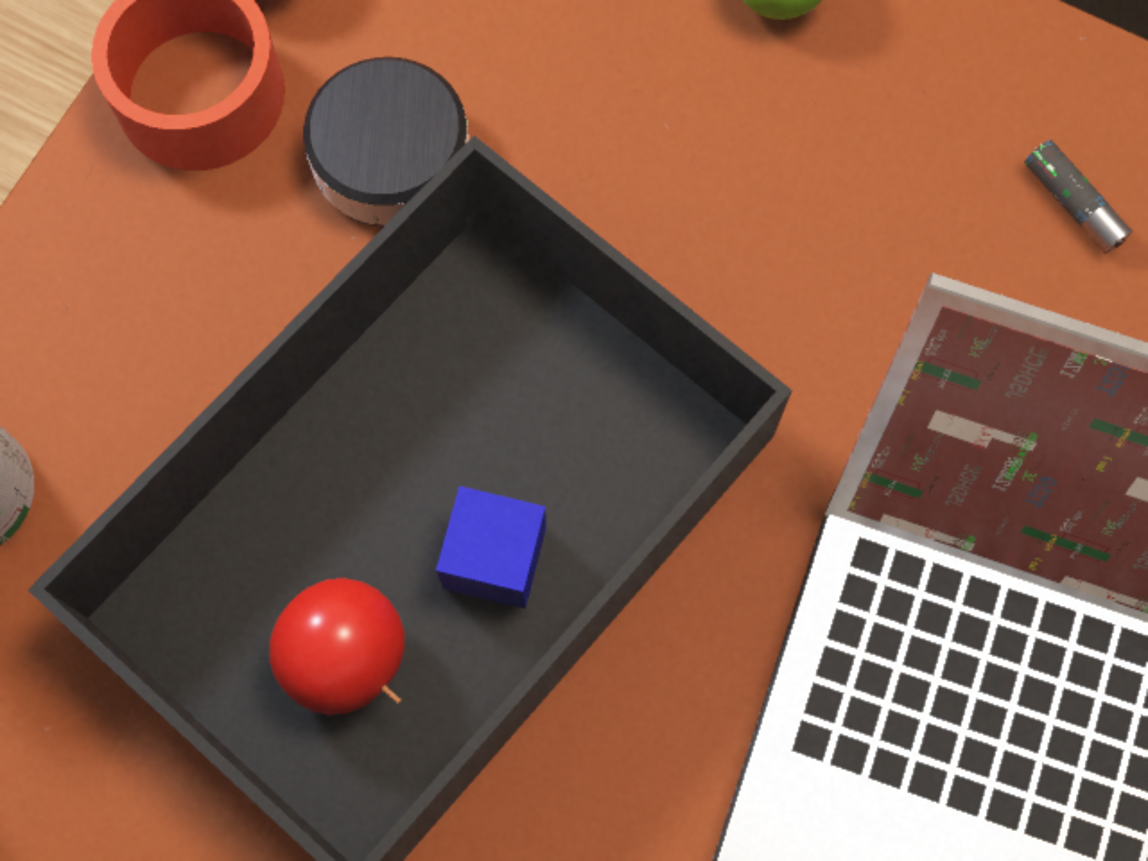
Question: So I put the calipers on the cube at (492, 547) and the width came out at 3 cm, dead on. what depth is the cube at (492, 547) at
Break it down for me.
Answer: Real size ~ 3.0 cm (your figure)
Edge pixels: (447, 535), (537, 558)
Size in the image = sqrt((537 - 447)**2 + (558 - 535)**2) = 93 px
Focal length ~ 1680 px
Depth = focal length * real size / size in the image = 1680 * 3.0 / 93 = 54.2 cm
